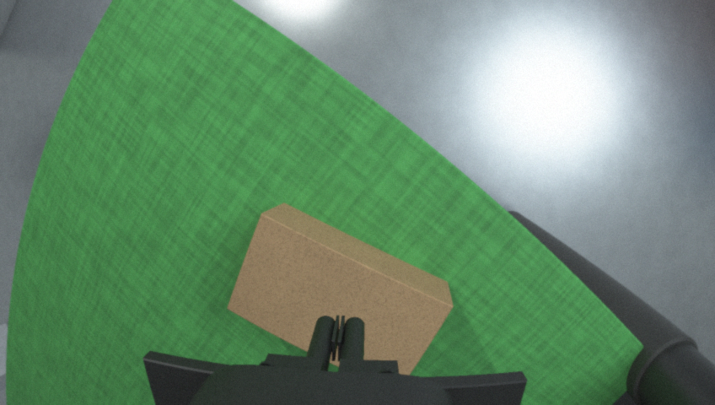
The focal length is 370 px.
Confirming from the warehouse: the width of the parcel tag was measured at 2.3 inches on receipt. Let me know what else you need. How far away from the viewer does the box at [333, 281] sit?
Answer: Seen from the camera, the box at [333, 281] lies at a depth of 9.9 inches.
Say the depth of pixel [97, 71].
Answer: Measured from the camera, pixel [97, 71] is 12.2 inches away.
